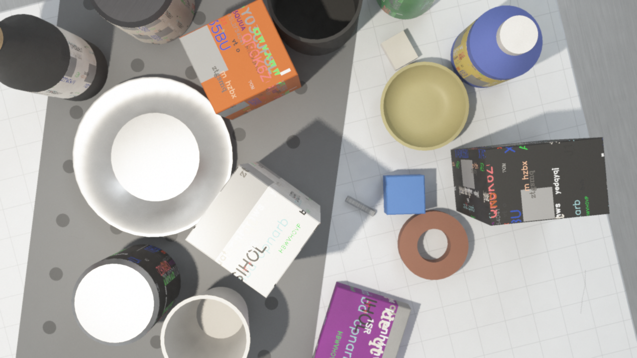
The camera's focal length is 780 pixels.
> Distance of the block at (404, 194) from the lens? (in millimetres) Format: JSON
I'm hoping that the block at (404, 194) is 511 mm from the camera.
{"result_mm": 726}
